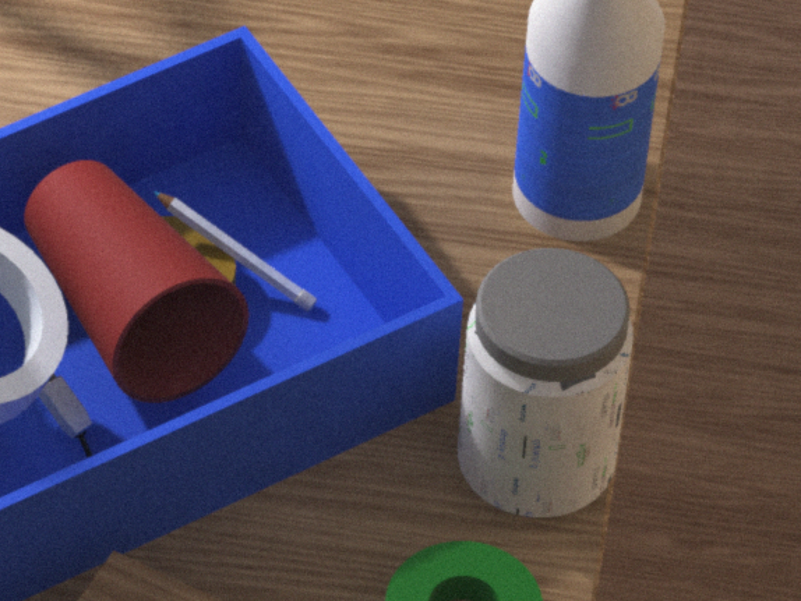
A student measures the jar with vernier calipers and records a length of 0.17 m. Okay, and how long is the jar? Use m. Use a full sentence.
The longest visible dimension of the jar is 0.17 meters.
